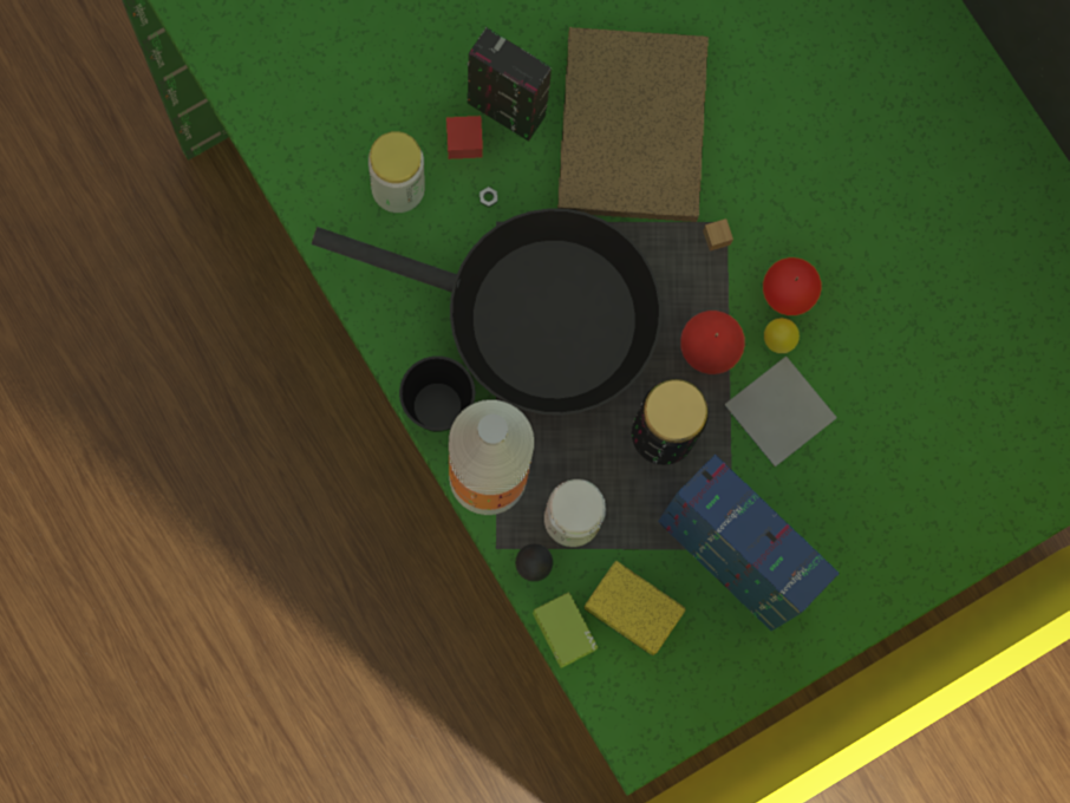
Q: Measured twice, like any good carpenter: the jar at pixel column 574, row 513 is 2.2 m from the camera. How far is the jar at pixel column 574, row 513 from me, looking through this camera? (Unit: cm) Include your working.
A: Depth ~ 220.0 cm (as stated)
Answer: 220.0 cm
